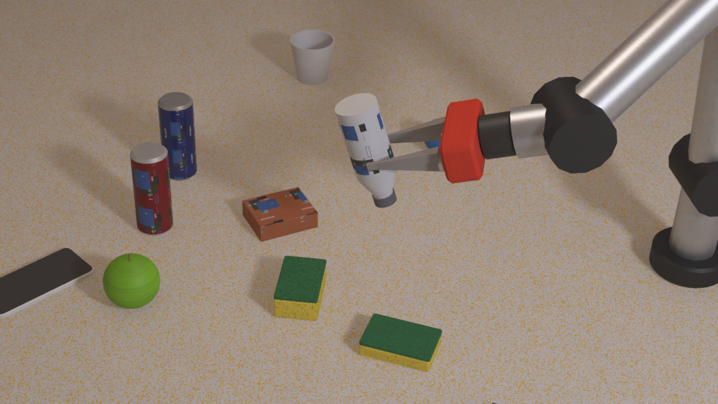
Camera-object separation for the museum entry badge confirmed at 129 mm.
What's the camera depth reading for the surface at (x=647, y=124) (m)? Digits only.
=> 2.03
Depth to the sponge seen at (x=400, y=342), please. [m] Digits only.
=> 1.52
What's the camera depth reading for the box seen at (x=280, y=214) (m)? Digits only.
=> 1.73
